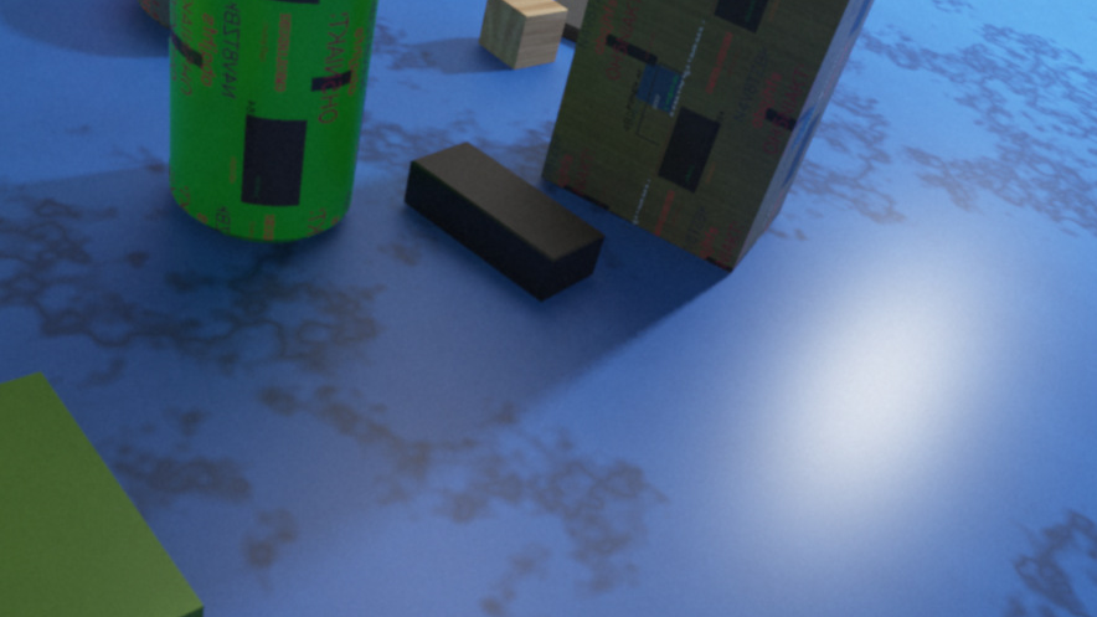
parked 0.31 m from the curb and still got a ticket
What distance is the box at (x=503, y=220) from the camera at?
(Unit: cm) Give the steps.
True span: about 8.1 cm
Edge pixels: (414, 159), (586, 277)
Apparent span = sqrt((586 - 414)^2 + (277 - 159)^2) = 209 px
Focal length: about 1060 px
Depth = focal length * true span / apparent span = 1060 * 8.1 / 209 = 41.1 cm
